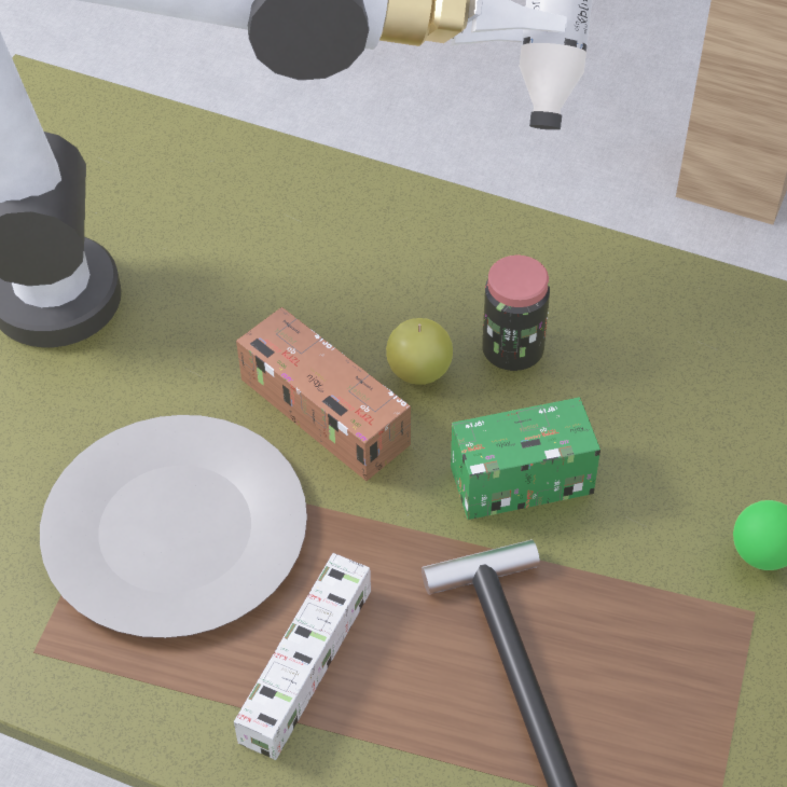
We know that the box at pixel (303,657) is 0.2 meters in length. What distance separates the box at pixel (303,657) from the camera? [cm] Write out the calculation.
Physical span ≈ 20.0 cm, as given
Endpoints: (250, 748), (355, 562)
Apparent span = √((355 − 250)² + (748 − 562)²) = 214 px
Focal length ≈ 1620 px
Depth = focal length × physical span / apparent span = 1620 × 20.0 / 214 = 151.4 cm
